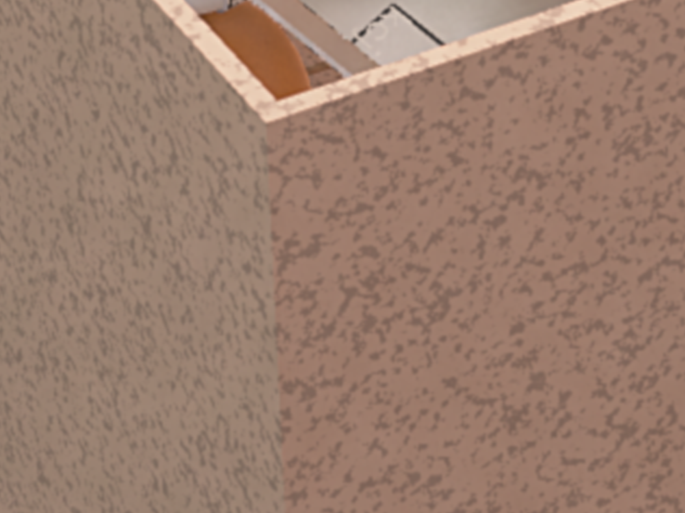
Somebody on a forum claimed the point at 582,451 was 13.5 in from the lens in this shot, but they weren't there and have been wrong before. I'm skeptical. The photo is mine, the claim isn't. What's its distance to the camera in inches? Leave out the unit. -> 25.5
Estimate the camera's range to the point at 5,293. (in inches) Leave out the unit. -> 29
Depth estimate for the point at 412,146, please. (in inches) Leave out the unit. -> 22.9
